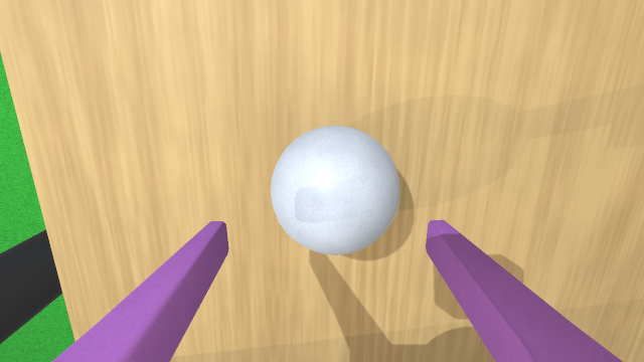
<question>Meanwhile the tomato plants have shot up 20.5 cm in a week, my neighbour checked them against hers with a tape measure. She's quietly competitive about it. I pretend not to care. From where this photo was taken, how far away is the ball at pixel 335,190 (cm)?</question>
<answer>13.1 cm</answer>
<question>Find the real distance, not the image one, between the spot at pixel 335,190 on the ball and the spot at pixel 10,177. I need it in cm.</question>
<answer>142.3 cm</answer>
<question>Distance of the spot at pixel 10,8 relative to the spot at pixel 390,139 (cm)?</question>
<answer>22 cm</answer>
